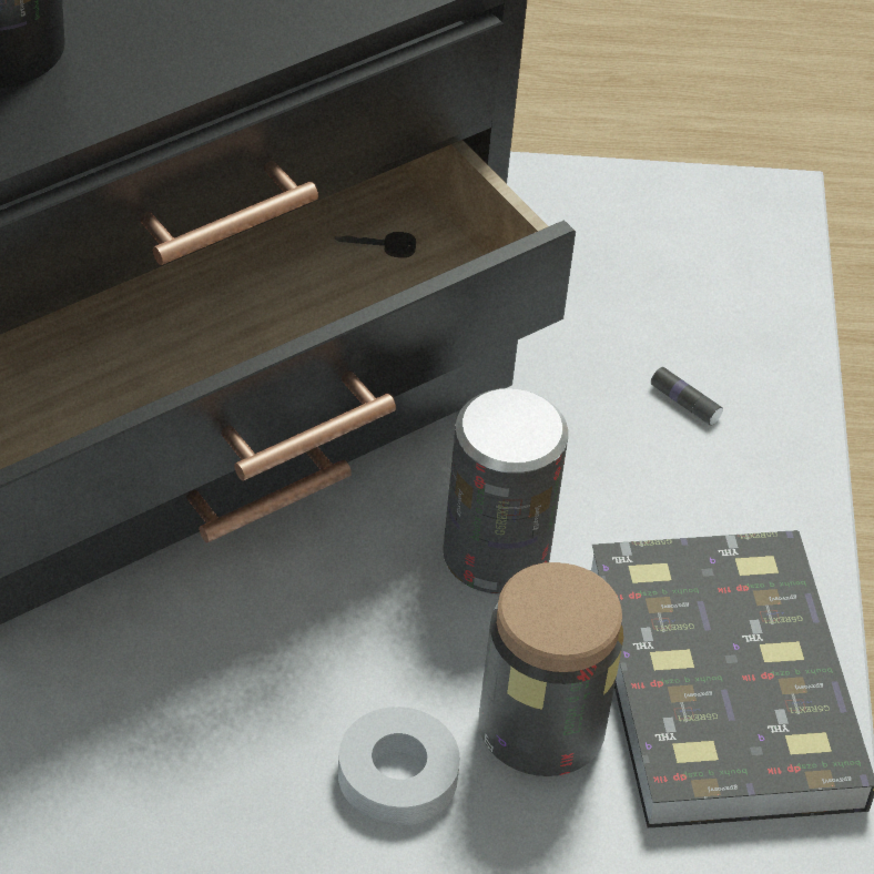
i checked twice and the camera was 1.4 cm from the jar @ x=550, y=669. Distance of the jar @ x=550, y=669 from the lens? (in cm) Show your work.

1.4 cm can't be right, so I'll go by the picture.
Real size ≈ 12.8 cm
Edge pixels: (529, 774), (569, 563)
Size in pixels = √((569 − 529)² + (774 − 563)²) = 215 px
Focal length ≈ 2570 px
Distance from the camera = focal length × real size ÷ size in pixels = 2570 × 12.8 ÷ 215 = 153.0 cm
